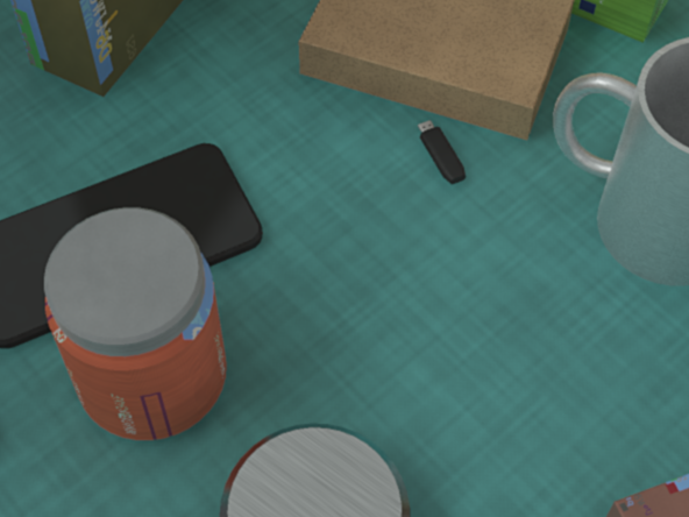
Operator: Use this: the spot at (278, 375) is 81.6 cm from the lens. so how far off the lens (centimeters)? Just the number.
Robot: 81.6
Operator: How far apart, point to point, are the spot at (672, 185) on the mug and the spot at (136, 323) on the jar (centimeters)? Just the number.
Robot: 33.5
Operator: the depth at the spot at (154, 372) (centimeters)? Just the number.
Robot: 70.8
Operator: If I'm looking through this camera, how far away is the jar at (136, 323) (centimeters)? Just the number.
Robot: 68.5
